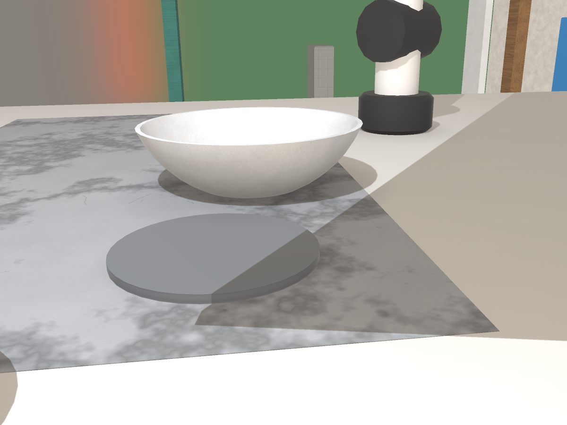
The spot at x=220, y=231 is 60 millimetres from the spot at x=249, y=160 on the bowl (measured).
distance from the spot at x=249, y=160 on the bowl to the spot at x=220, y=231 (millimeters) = 60
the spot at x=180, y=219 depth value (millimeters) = 381
